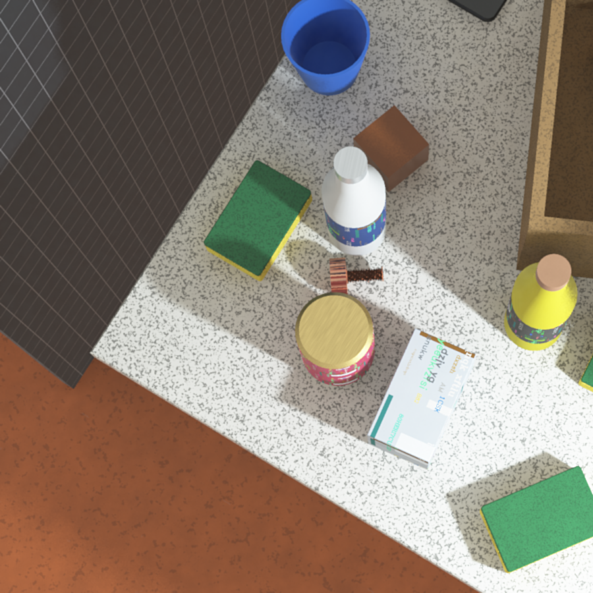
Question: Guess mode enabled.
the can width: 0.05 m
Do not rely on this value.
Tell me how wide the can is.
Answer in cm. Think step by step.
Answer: Depth ≈ 158.1 cm
Opposite edges: (296, 342), (374, 335)
Apparent size = √((374 − 296)² + (342 − 335)²) = 78 px
Focal length ≈ 1680 px
Real size = depth × apparent size ÷ focal length = 158.1 × 78 ÷ 1680 = 7.3 cm
